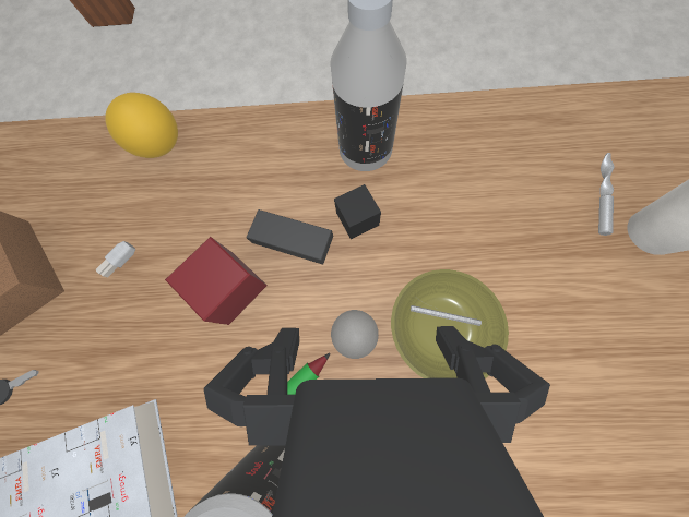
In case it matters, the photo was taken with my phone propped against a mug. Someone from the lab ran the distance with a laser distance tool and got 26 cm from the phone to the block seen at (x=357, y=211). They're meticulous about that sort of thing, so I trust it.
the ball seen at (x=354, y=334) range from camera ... 22 cm
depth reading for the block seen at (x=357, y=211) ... 26 cm
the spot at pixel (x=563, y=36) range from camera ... 112 cm
